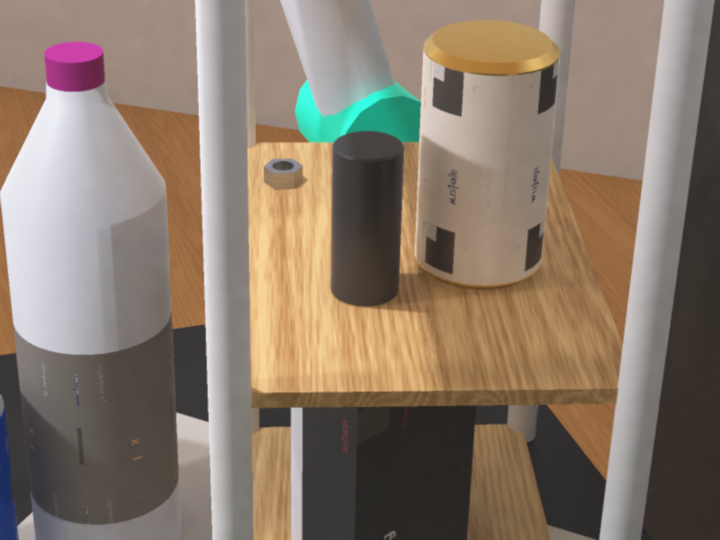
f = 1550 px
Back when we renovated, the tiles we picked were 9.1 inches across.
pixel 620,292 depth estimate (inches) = 107.3
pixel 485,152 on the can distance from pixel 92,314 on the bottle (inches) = 9.1
